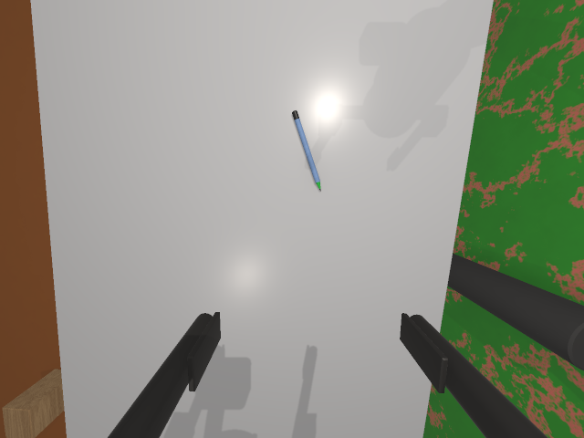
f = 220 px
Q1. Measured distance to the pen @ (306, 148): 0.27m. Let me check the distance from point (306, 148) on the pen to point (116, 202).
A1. 0.26m

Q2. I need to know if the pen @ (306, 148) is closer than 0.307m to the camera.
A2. yes

